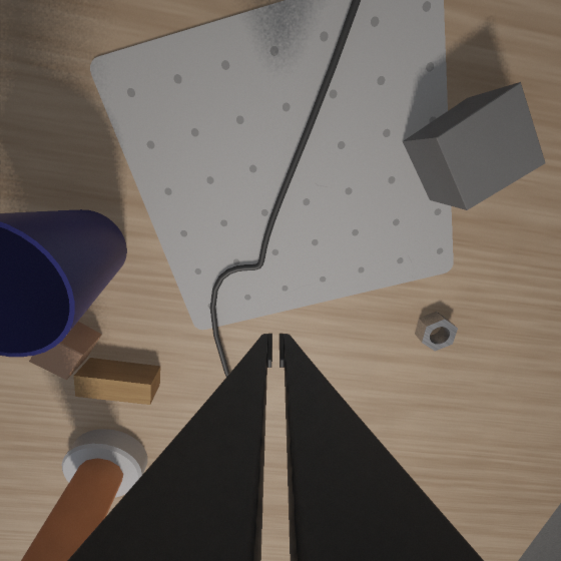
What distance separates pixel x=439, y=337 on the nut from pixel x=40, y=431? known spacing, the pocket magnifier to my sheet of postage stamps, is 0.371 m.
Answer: 0.461 m
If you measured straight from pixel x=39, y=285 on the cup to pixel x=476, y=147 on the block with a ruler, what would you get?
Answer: 0.34 m
